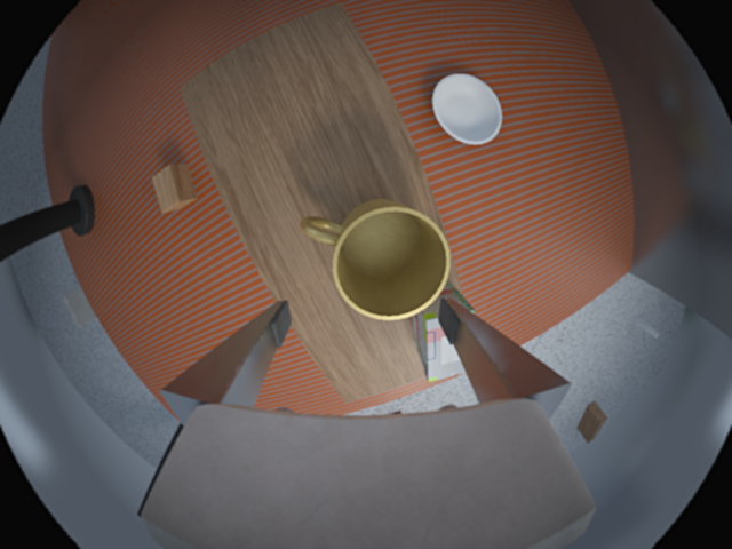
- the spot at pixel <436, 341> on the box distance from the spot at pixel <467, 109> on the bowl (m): 0.254
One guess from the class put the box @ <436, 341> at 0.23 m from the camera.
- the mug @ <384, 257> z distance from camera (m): 0.271
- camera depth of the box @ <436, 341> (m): 0.233
